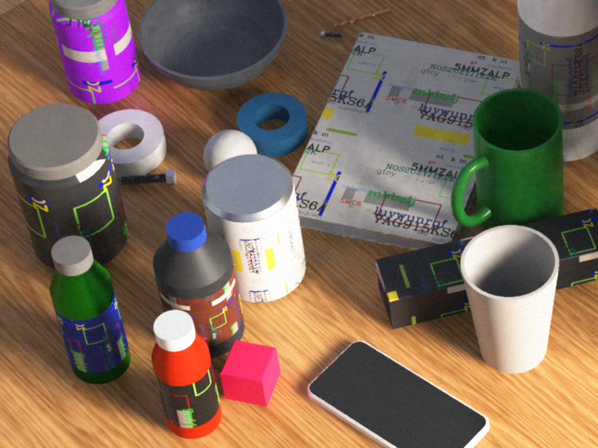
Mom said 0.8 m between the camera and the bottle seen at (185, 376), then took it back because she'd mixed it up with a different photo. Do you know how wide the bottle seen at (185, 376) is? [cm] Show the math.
Distance ≈ 172.7 cm
Edges: (157, 380), (212, 367)
Size in pixels = √((212 - 157)² + (380 - 367)²) = 57 px
Focal length ≈ 2240 px
Physical size = distance × size in pixels / focal length = 172.7 × 57 / 2240 = 4.4 cm
